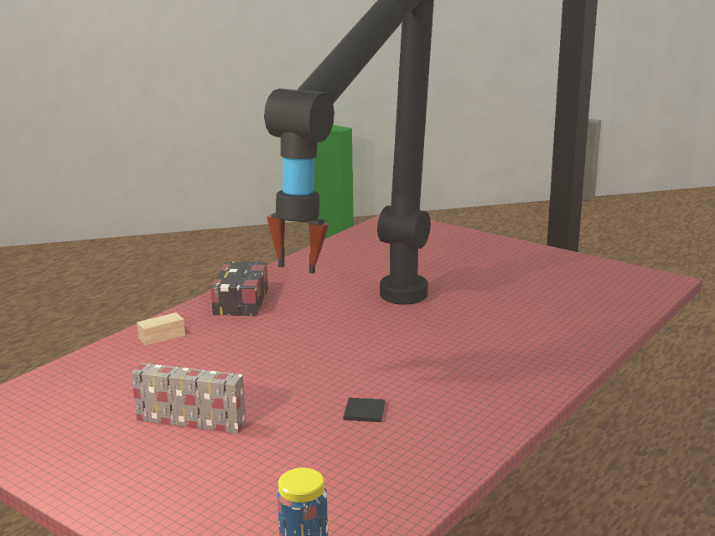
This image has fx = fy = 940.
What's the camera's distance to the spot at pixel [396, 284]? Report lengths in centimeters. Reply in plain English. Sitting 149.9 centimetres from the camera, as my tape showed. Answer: The distance from the camera to the spot at pixel [396, 284] is 149.9 centimetres.
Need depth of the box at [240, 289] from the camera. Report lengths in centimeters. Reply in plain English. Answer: The box at [240, 289] sits 144.4 centimetres from the camera.
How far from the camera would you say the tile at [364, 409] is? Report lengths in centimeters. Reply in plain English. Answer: The tile at [364, 409] is at a depth of 118 centimetres.
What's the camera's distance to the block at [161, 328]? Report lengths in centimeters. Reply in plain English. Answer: The distance between the lens and the block at [161, 328] is 137.4 centimetres.
